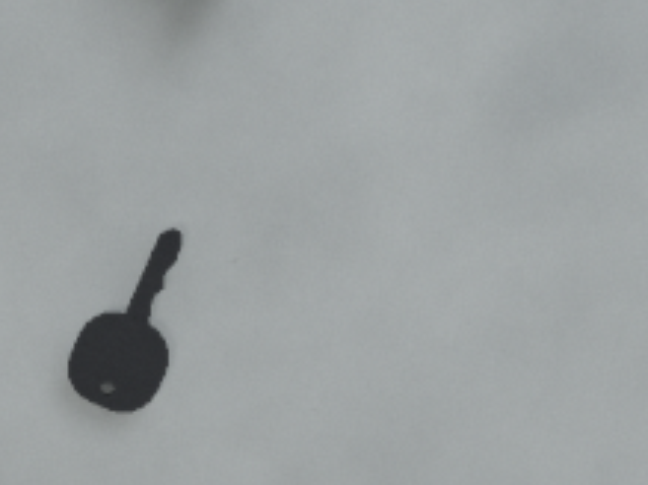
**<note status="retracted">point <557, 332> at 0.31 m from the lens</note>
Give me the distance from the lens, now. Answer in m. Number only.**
0.27

